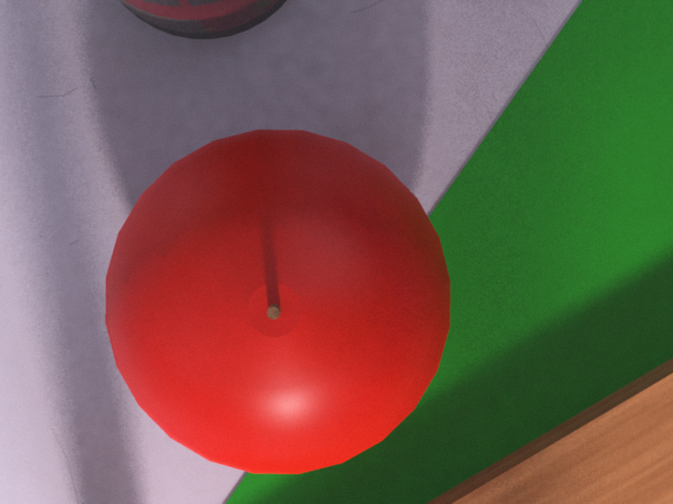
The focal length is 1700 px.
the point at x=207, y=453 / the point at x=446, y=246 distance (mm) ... 85
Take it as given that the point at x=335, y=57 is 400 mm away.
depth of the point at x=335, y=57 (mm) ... 400
